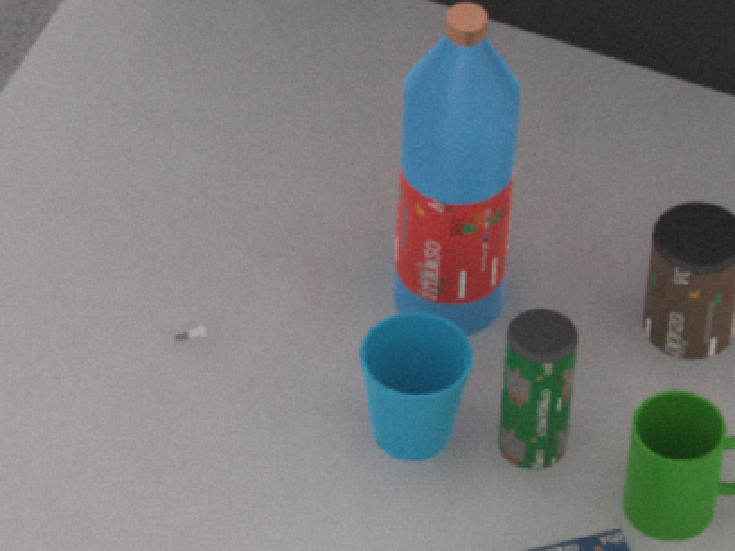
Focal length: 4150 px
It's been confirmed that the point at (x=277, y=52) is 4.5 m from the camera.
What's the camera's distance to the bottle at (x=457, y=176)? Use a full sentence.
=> The distance between the lens and the bottle at (x=457, y=176) is 4.1 m.
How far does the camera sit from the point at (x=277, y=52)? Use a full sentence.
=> The point at (x=277, y=52) is at a depth of 4.5 m.
